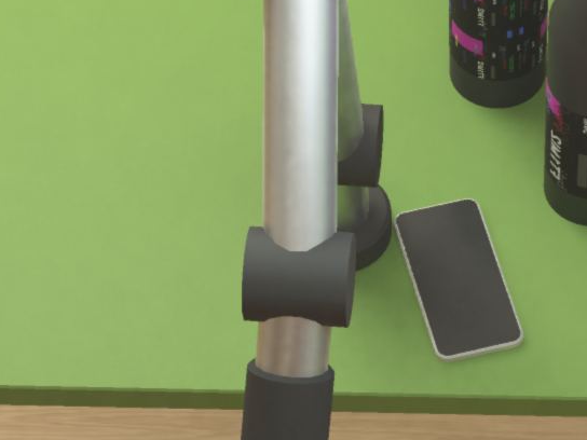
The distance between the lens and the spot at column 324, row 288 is 2.48 metres.
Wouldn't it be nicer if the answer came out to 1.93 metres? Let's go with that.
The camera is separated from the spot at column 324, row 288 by 2.48 metres.
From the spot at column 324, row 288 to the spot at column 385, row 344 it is 0.42 metres.
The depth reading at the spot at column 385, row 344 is 2.9 metres.
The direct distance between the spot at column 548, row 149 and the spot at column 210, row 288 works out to 0.32 metres.
